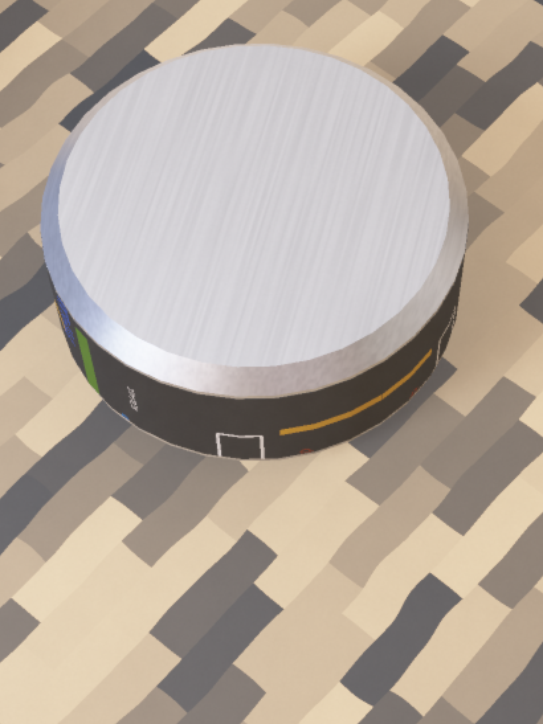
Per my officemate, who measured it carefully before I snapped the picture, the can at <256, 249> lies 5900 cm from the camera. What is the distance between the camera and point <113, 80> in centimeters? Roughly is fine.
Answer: 39 cm
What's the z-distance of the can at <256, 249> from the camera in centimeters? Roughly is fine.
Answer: It looks closer to 33 cm, so I'd double-check that 5900 cm.
